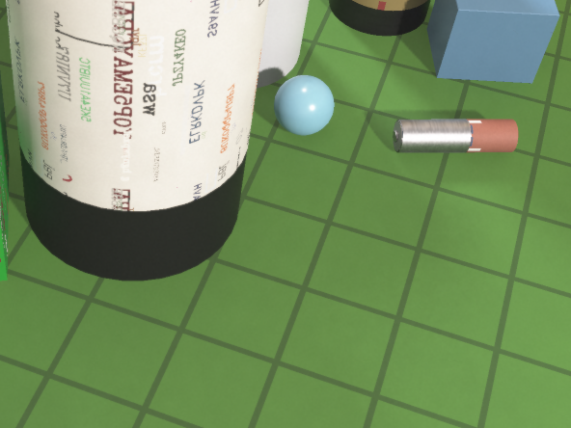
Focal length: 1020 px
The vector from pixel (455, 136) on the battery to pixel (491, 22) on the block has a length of 59 mm.
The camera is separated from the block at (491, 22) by 448 mm.
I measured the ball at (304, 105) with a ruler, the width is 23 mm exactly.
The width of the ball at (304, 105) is 23 mm.
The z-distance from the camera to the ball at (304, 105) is 399 mm.
